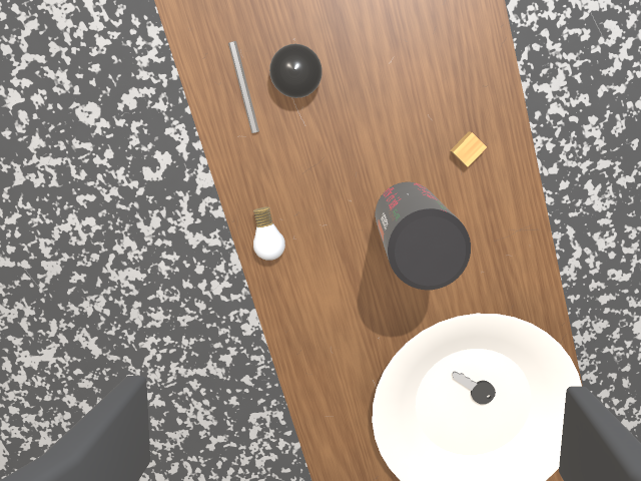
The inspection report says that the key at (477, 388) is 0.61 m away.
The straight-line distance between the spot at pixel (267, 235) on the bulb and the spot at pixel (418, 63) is 0.208 m.
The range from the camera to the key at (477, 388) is 0.61 m.
